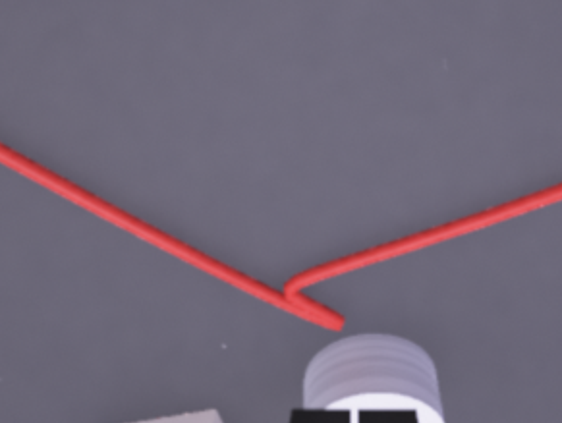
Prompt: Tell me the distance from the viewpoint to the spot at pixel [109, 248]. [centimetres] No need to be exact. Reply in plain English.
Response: Somewhere near 22 cm.

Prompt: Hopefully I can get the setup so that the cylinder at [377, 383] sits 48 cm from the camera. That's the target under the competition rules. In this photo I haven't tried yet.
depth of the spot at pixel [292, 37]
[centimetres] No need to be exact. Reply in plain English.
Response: About 17 cm from the camera.

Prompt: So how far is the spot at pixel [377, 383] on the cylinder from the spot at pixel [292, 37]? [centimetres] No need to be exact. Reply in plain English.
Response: Roughly 11 cm.

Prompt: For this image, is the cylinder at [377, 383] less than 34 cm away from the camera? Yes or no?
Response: yes

